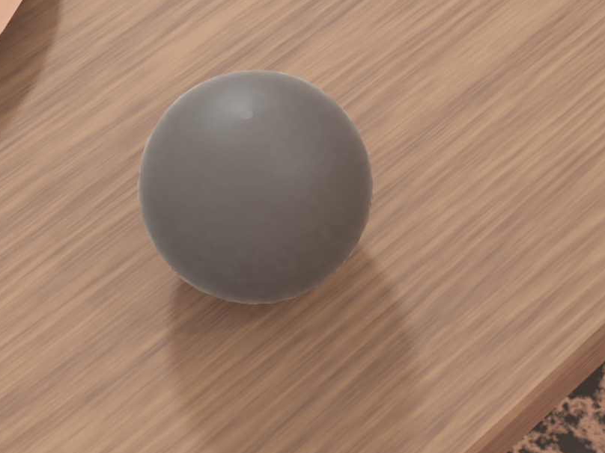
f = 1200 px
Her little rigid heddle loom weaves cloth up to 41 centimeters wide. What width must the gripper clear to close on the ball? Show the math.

Depth: about 32.9 cm
Edges: (142, 215), (368, 158)
Span in pixels = sqrt((368 - 142)^2 + (215 - 158)^2) = 233 px
Actual span = depth * span in pixels / focal length = 32.9 * 233 / 1200 = 6.4 cm
